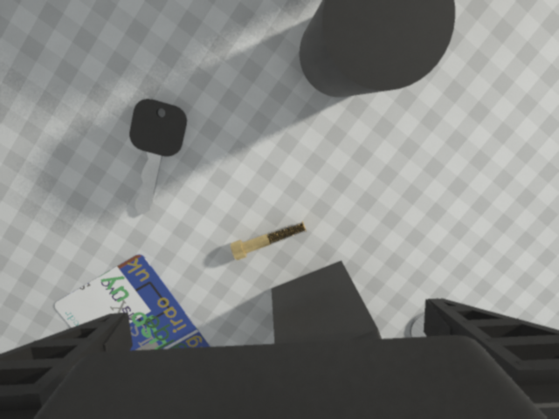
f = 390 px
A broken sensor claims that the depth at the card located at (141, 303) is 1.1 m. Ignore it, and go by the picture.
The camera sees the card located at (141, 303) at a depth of 0.2 m.
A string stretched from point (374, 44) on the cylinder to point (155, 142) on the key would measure 0.11 m.
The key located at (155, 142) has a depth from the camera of 0.18 m.
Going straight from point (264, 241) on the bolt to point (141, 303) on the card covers 0.07 m.
